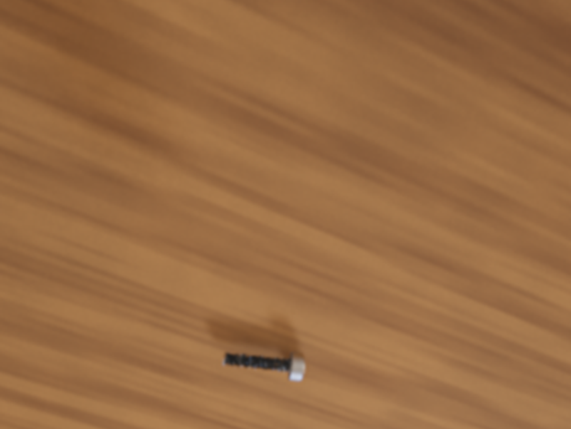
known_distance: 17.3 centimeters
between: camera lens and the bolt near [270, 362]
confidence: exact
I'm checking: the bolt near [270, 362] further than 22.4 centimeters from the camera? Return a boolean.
false

